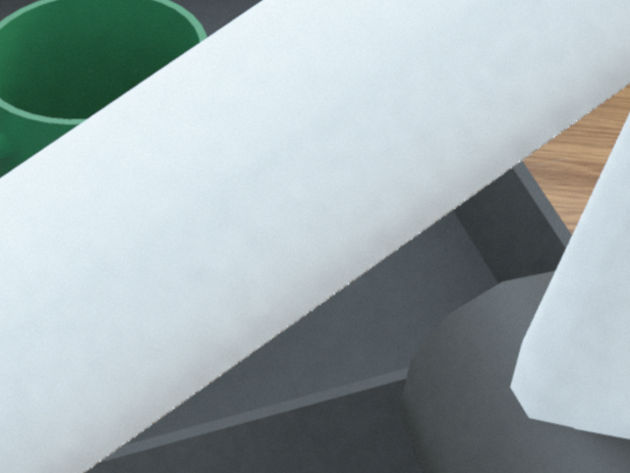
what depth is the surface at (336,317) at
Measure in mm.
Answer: 1197mm
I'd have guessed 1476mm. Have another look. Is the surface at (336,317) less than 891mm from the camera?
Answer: nope
